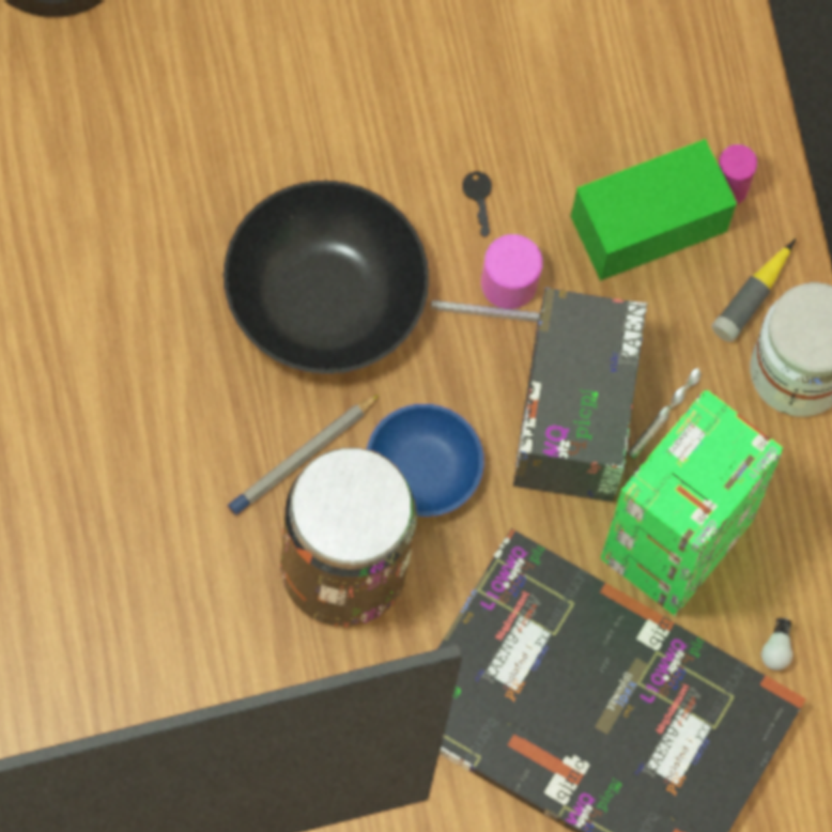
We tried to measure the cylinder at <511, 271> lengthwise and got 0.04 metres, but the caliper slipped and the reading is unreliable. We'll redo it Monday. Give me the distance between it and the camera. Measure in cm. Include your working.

True size ≈ 5.3 cm
Edge pixels: (503, 307), (519, 236)
Apparent size = √((519 - 503)² + (307 - 236)²) = 73 px
Focal length ≈ 4570 px
Depth = focal length · true size / apparent size = 4570 · 5.3 / 73 = 331.8 cm
